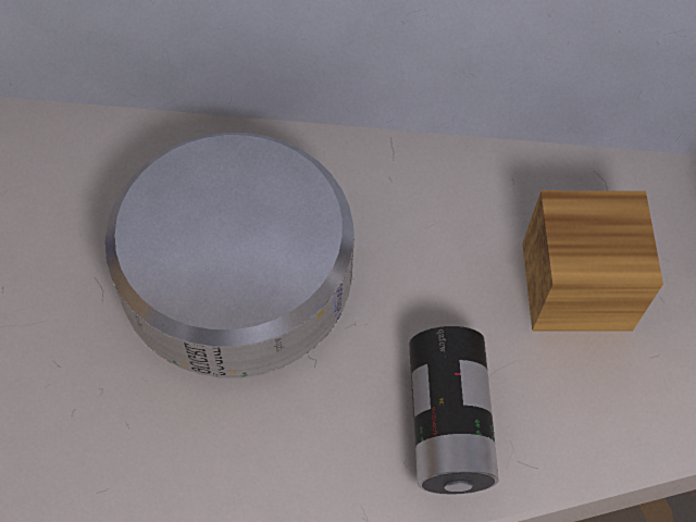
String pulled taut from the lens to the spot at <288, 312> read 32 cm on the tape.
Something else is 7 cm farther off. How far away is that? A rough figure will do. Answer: 39 cm
